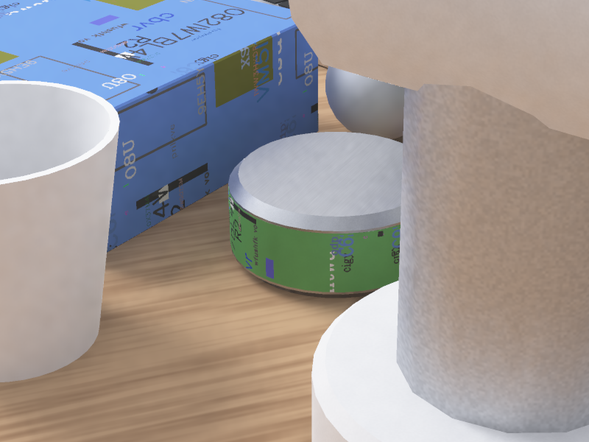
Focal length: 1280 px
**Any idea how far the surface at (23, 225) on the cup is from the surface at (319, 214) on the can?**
116 mm or so.

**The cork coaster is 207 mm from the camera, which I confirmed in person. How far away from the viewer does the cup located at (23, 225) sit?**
It's about 406 mm away.

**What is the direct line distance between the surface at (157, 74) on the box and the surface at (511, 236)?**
I get 241 mm.

